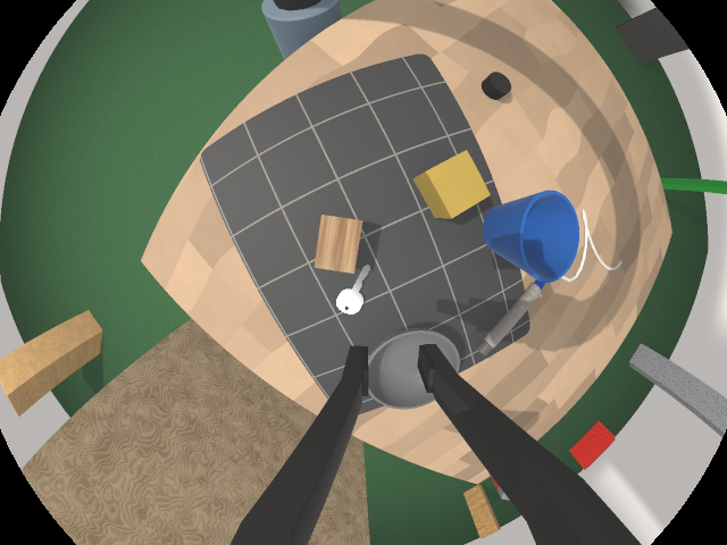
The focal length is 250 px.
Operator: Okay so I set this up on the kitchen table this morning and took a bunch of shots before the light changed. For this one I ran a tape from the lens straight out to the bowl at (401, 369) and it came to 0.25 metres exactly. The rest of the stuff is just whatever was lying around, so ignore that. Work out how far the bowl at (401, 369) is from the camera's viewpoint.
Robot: 0.25 metres
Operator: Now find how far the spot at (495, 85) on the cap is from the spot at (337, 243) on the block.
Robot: approx. 0.227 metres
